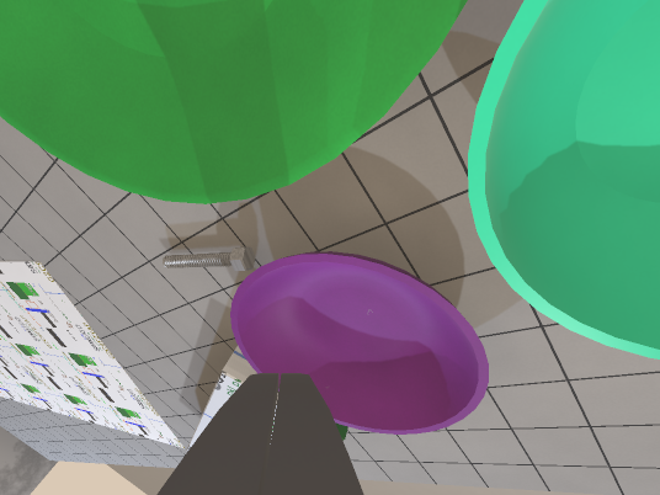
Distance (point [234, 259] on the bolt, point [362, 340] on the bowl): 6.4 centimeters
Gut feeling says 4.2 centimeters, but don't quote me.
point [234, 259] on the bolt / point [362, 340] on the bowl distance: 6.4 centimeters
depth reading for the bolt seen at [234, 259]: 13.8 centimeters
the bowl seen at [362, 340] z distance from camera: 15.1 centimeters
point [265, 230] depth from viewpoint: 13.7 centimeters
